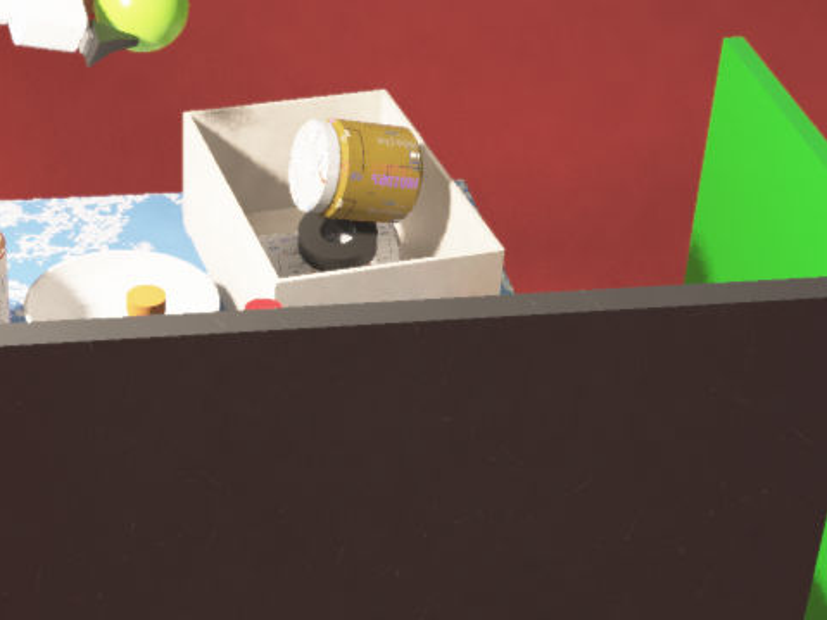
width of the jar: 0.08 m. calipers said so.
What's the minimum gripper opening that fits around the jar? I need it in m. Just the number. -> 0.08
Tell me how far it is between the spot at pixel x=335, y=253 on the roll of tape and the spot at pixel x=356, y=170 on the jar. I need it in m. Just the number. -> 0.08
